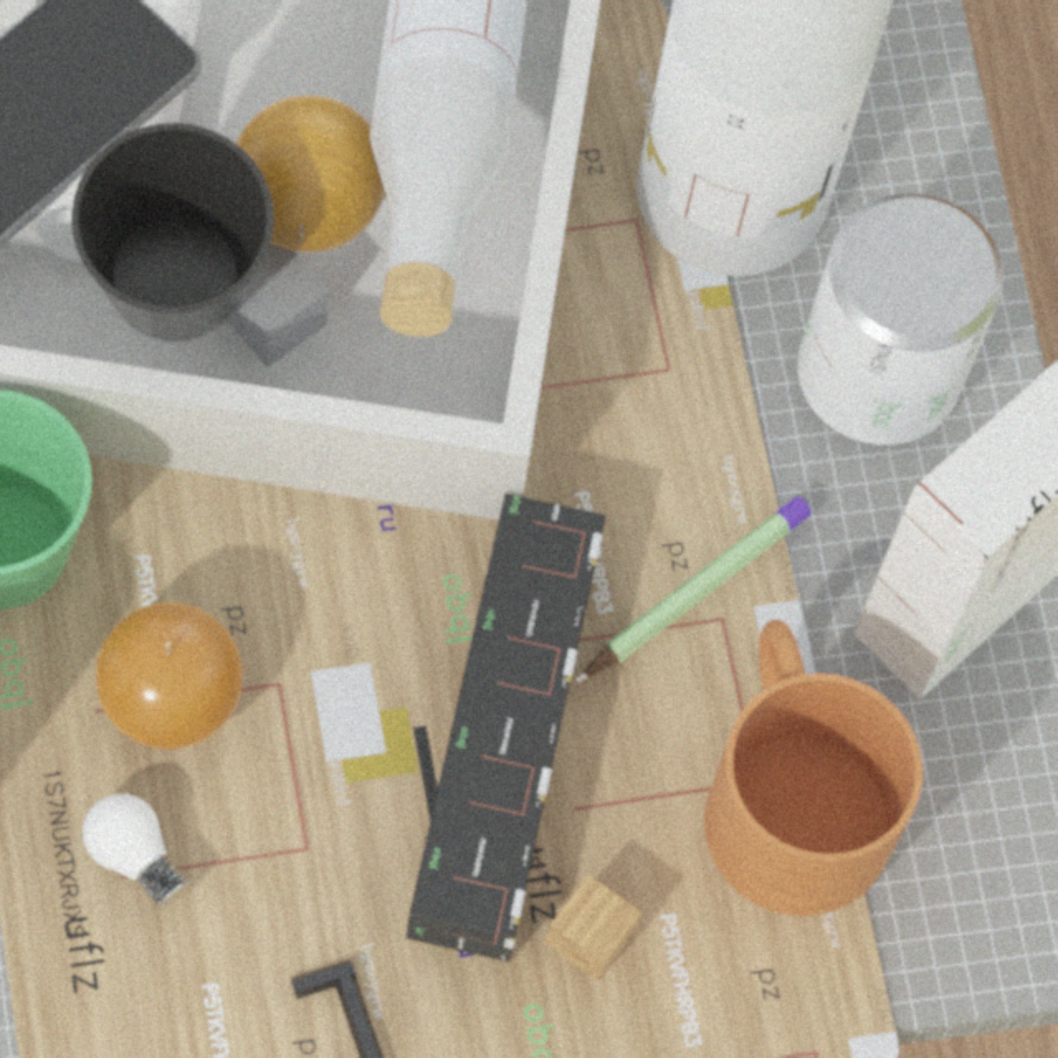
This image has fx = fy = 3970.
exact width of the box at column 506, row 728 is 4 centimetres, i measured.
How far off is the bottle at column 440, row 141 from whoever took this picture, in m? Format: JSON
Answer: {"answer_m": 1.51}
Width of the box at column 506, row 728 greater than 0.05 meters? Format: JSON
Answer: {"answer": false}
